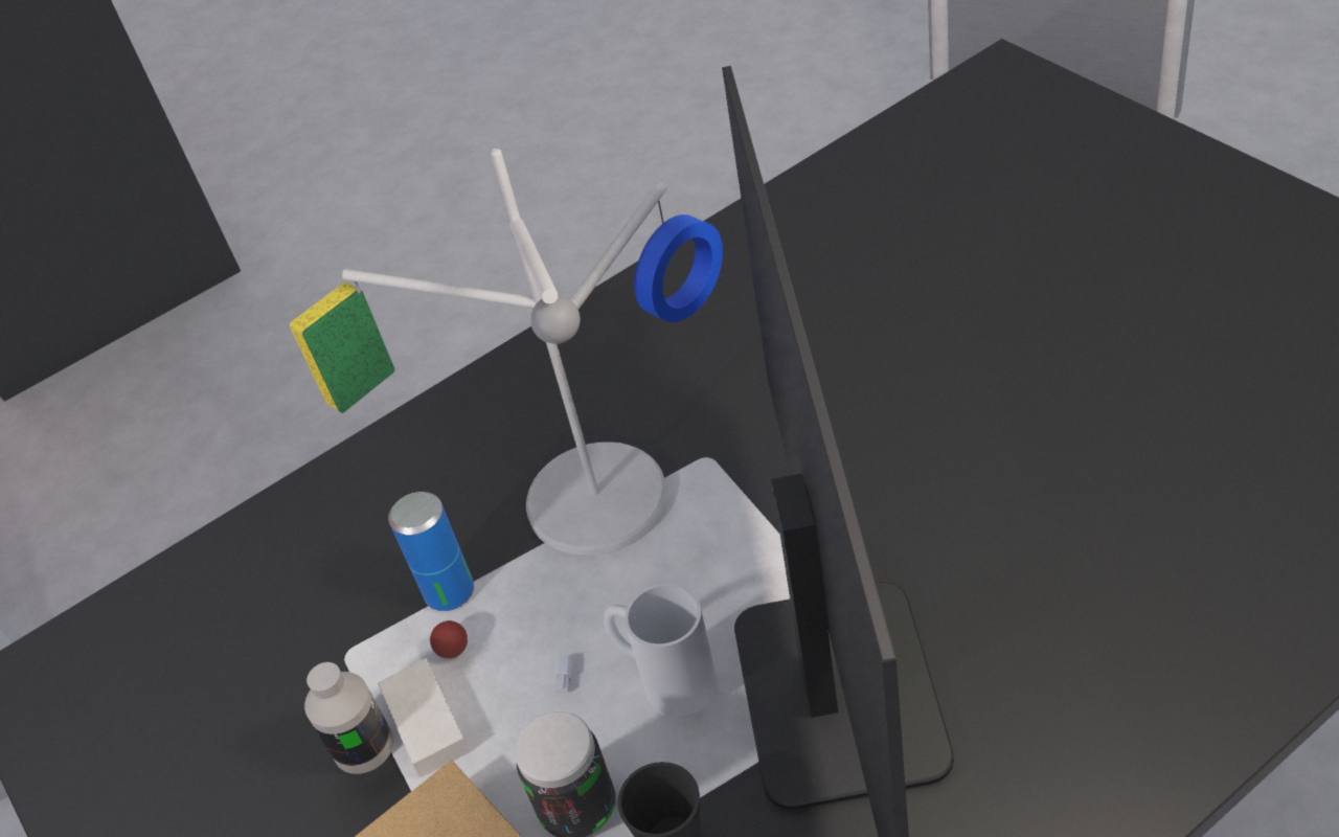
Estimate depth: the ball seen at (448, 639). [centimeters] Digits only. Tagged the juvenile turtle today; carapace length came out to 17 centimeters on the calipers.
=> 141.2
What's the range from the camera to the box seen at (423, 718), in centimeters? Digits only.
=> 136.1
